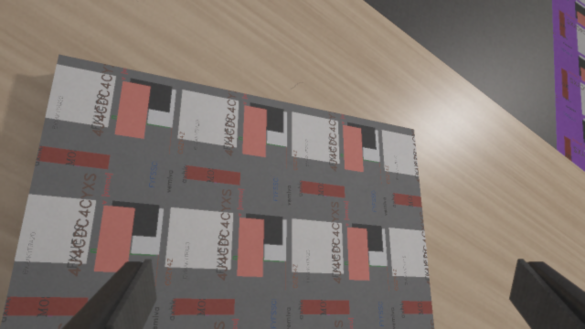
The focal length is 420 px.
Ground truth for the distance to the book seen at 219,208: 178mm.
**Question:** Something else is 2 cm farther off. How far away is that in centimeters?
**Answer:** 19.8 cm.

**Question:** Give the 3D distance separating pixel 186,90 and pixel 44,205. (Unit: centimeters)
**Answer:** 7.4 cm.

